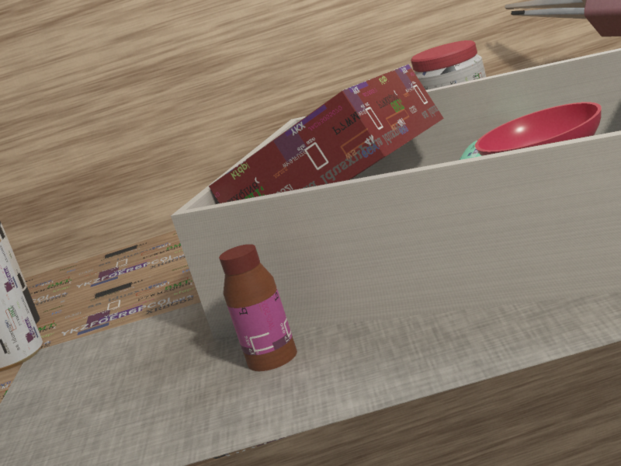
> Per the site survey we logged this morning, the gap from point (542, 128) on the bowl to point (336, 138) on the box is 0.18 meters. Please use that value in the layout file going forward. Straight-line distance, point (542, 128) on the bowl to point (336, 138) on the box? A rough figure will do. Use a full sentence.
Between point (542, 128) on the bowl and point (336, 138) on the box, the distance is 0.18 meters.
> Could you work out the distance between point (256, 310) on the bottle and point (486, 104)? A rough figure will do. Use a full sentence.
The 3D distance between point (256, 310) on the bottle and point (486, 104) comes to 0.38 meters.
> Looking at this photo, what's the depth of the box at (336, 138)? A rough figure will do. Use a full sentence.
The box at (336, 138) has a depth from the camera of 0.79 meters.
